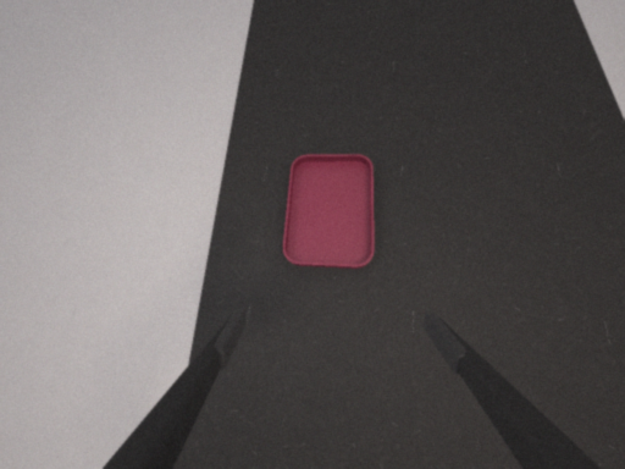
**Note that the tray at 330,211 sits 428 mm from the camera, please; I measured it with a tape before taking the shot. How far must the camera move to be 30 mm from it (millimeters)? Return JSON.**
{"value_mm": 398}

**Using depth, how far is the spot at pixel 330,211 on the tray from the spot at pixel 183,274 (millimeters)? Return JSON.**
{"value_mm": 1080}

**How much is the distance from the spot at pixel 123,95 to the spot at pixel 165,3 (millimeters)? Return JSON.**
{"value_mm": 993}

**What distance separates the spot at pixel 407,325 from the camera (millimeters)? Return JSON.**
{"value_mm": 362}

